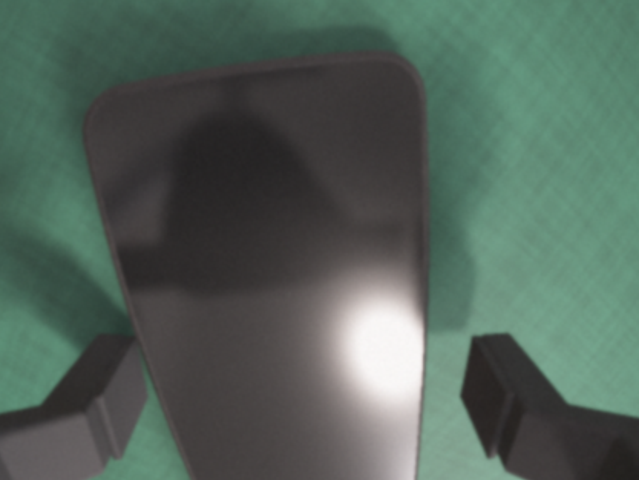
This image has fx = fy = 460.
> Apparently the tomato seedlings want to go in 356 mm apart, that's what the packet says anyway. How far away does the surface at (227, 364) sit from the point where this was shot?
About 103 mm from the camera.
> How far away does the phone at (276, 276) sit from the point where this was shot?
Looks like 96 mm.
